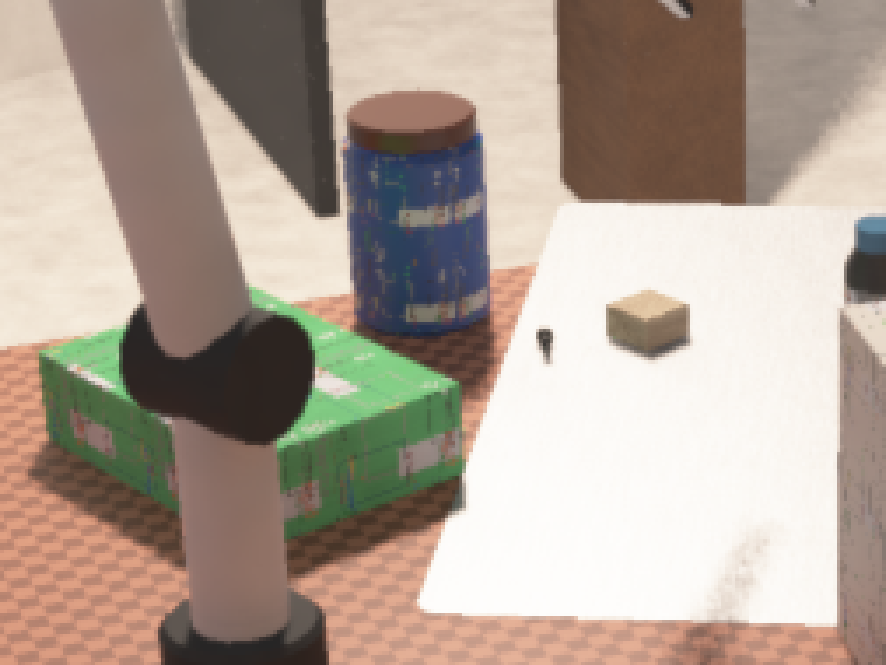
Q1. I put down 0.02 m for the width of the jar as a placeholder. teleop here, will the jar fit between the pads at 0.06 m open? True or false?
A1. False

